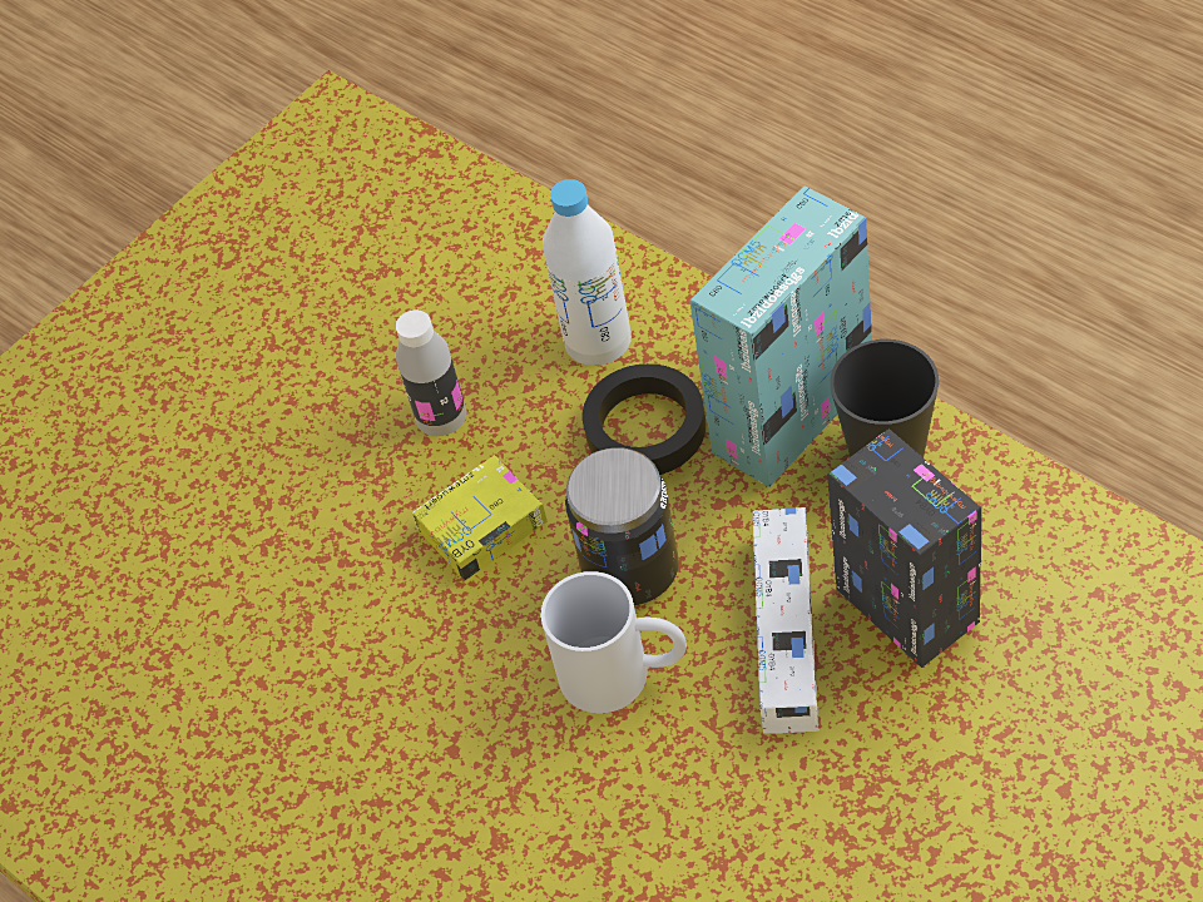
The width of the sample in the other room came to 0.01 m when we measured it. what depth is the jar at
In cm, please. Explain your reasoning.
True size ≈ 7.9 cm
Endpoints: (573, 539), (669, 515)
Size in pixels = sqrt((669 - 573)^2 + (539 - 515)^2) = 99 px
Focal length ≈ 2210 px
Distance from the camera = focal length * true size / size in pixels = 2210 * 7.9 / 99 = 176.4 cm
